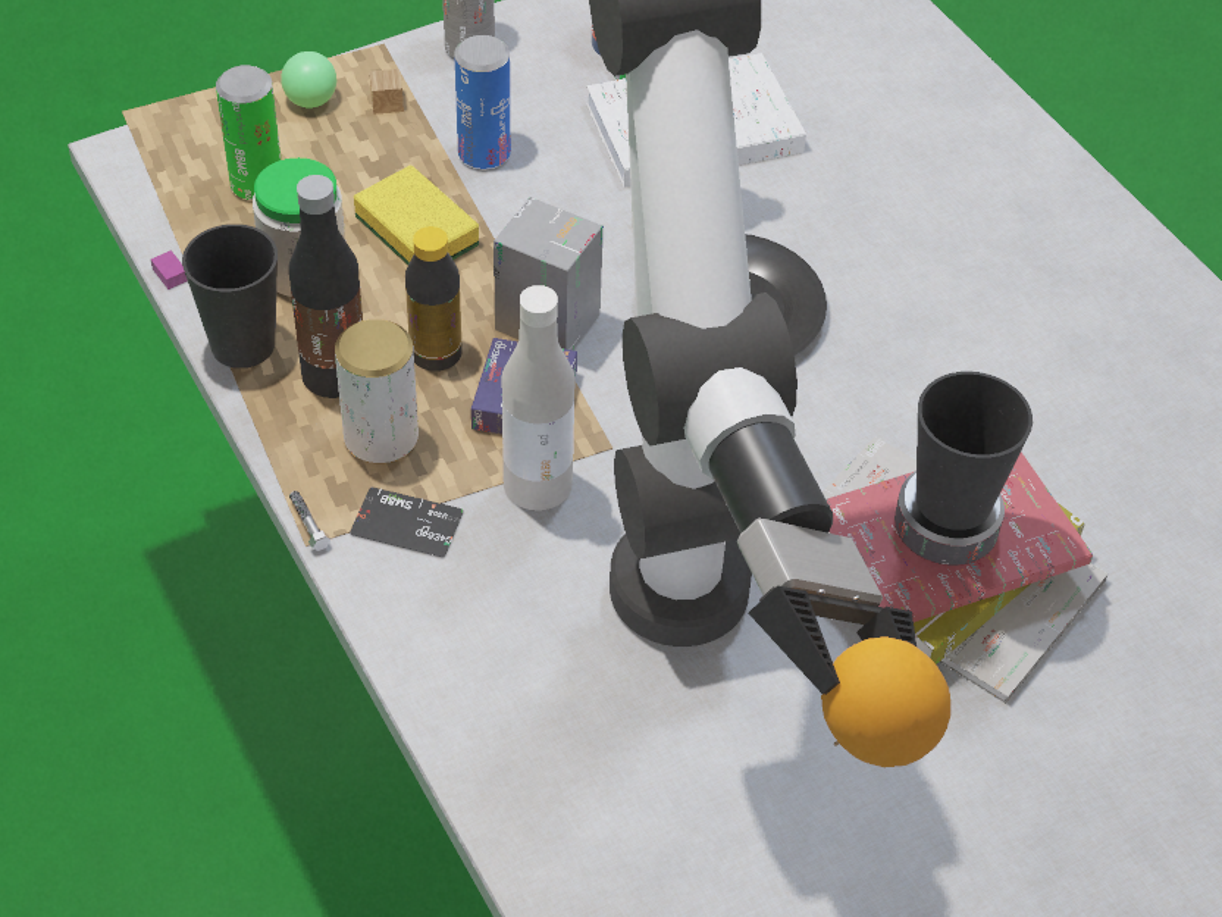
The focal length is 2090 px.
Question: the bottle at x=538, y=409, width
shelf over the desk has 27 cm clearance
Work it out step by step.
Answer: Distance from the camera: about 170.1 cm
Opposite edges: (503, 397), (573, 397)
Size in the image = 573 - 503 = 70 px
True size = distance from the camera * size in the image / focal length = 170.1 * 70 / 2090 = 5.7 cm
